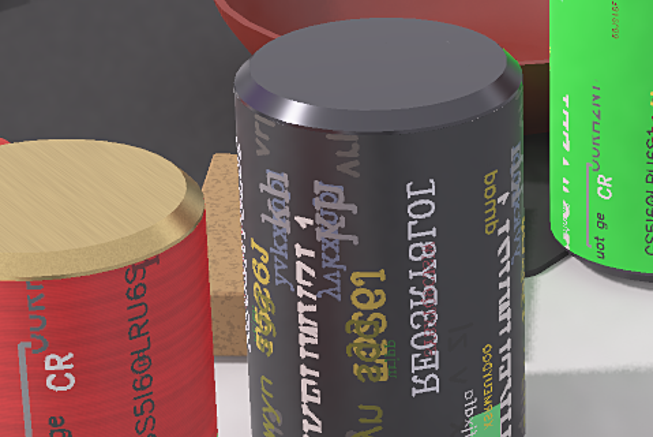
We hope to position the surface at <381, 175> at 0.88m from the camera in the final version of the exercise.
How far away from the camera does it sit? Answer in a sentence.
The surface at <381, 175> is at a depth of 0.736m.

